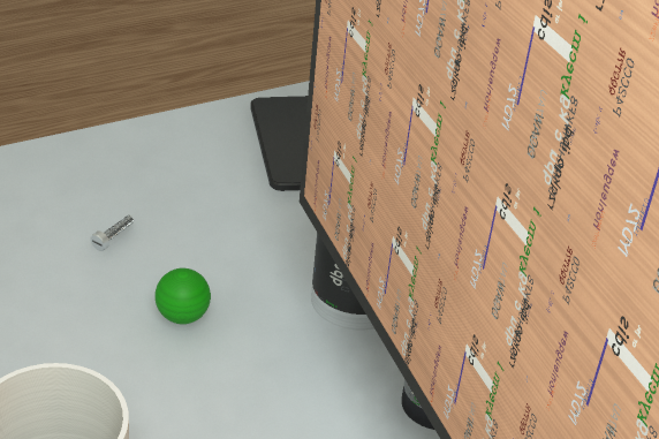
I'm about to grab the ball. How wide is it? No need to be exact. Edge to edge, the ball spans 0.04 meters.
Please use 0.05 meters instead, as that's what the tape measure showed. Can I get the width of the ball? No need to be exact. Width-wise, the ball comes in at 0.05 meters.
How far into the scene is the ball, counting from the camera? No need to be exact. The ball has a depth from the camera of 1 meter.
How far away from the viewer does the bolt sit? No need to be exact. The camera depth at the bolt is 1.12 meters.
